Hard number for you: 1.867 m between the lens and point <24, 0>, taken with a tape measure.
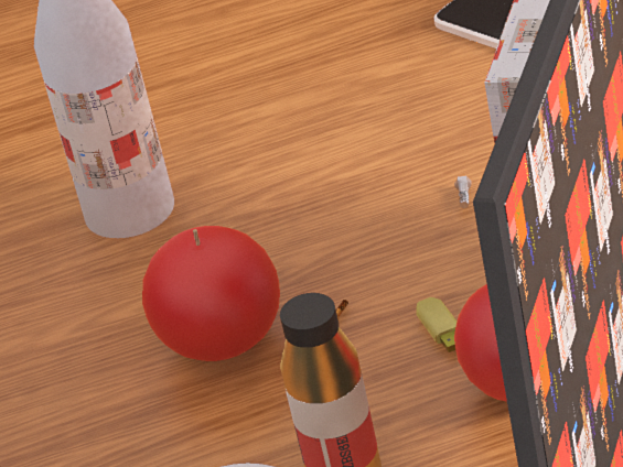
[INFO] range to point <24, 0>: 1.867 m.
